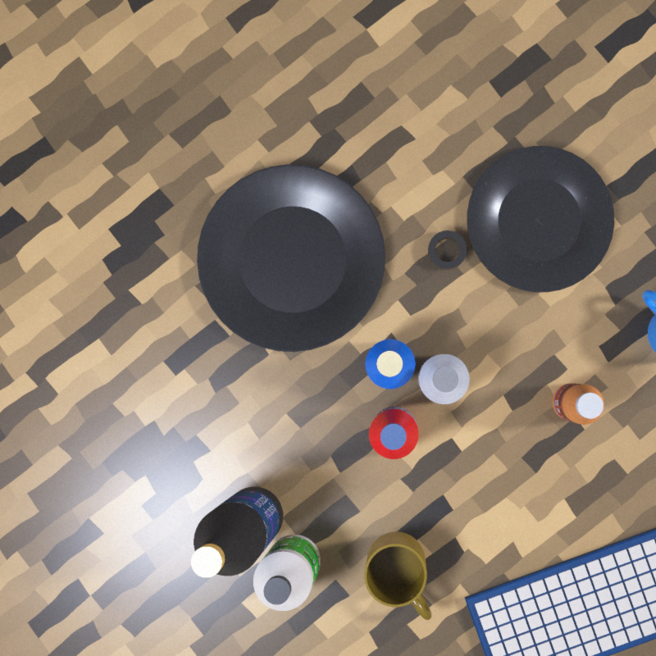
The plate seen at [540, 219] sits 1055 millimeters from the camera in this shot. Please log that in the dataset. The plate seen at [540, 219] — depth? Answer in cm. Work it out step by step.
Depth = 105.5 cm (your figure)
No estimate is needed, so the answer is 105.5 cm.
